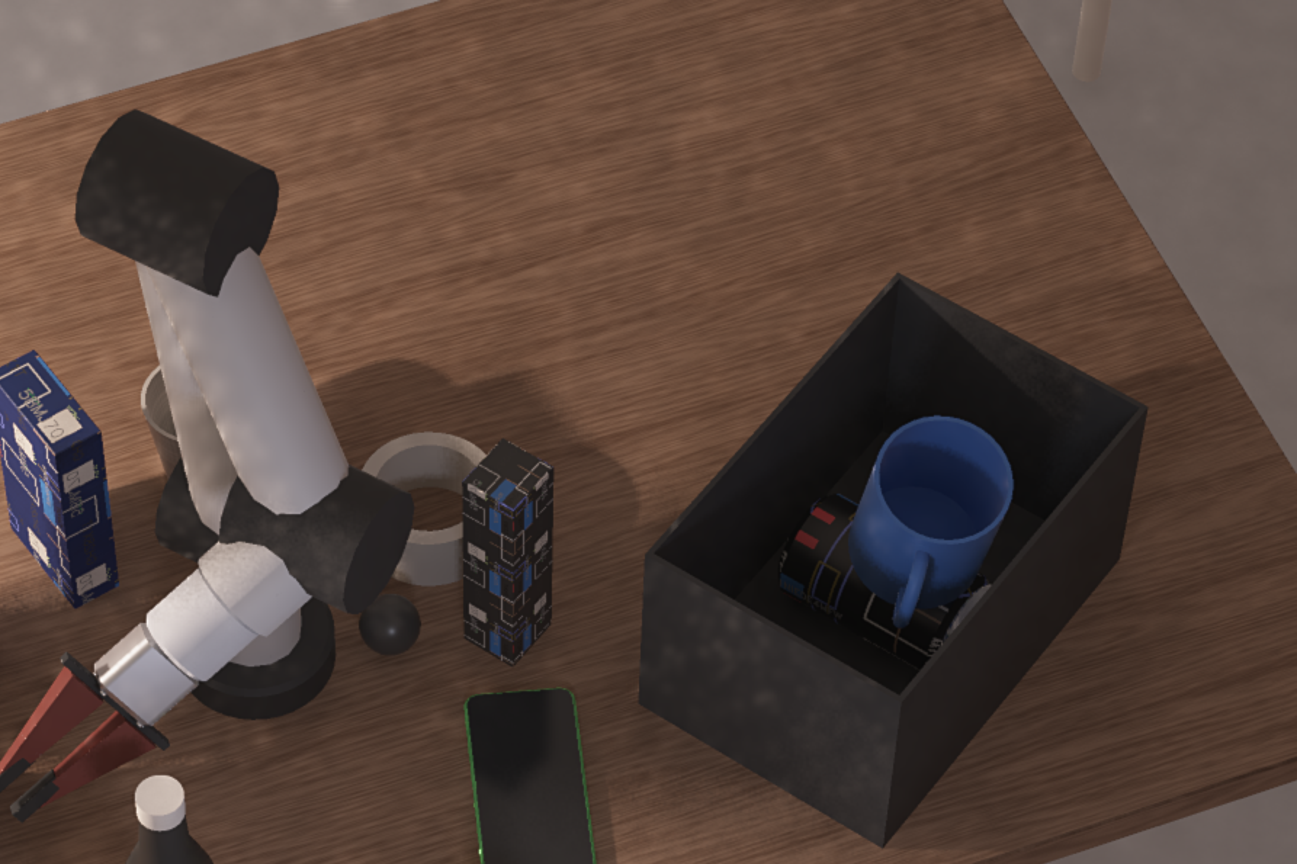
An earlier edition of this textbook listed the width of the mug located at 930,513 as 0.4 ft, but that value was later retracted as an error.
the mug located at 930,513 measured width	0.3 ft
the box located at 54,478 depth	9.8 ft
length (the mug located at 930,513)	0.4 ft
